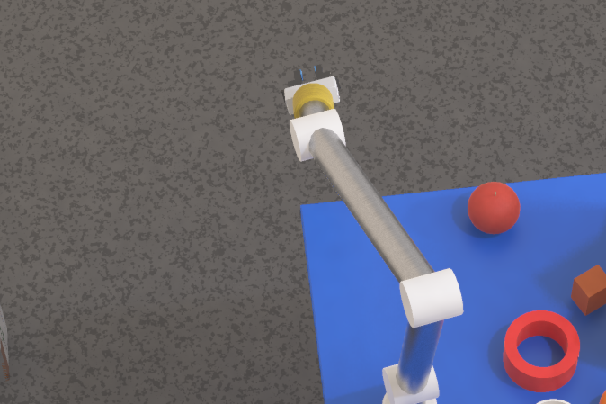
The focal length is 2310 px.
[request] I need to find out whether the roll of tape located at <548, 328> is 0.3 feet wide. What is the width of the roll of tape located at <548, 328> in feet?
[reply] 0.4 feet
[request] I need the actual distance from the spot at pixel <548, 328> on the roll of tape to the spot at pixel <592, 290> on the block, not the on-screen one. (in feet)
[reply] 0.3 feet
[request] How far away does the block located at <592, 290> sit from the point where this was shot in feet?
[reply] 11.2 feet
